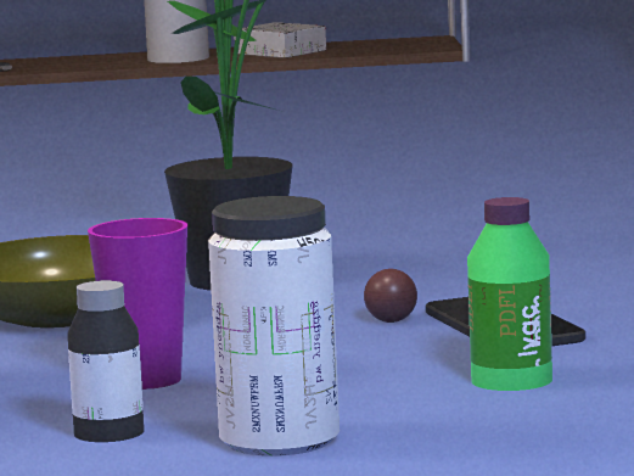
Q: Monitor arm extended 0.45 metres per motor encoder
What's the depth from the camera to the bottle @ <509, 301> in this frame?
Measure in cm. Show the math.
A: Actual size ≈ 5.3 cm
Edge pixels: (469, 295), (549, 292)
Size in pixels = √((549 - 469)² + (295 - 292)²) = 80 px
Focal length ≈ 2730 px
Distance = focal length × actual size / size in pixels = 2730 × 5.3 / 80 = 180.9 cm
